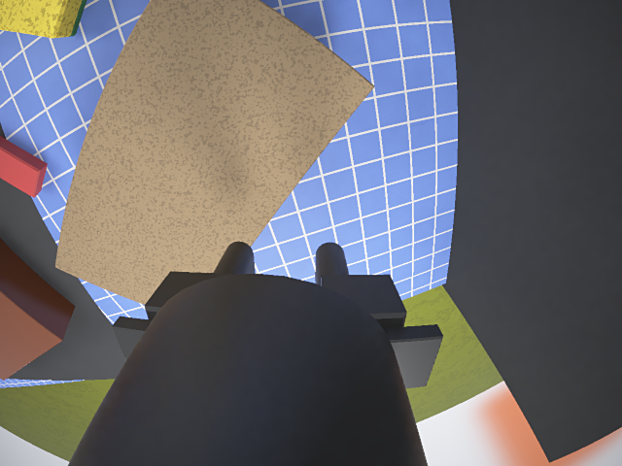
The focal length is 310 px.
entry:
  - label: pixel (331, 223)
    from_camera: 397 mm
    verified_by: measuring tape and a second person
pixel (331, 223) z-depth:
397 mm
